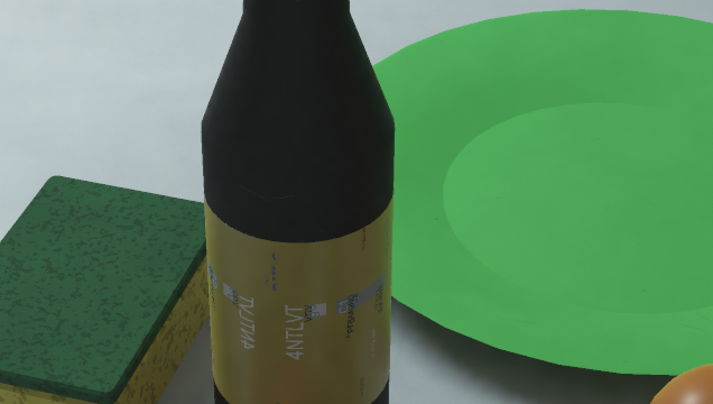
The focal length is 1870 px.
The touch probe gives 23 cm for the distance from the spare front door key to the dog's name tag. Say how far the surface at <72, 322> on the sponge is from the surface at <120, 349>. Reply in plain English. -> The 3D distance between the surface at <72, 322> on the sponge and the surface at <120, 349> comes to 2.4 cm.
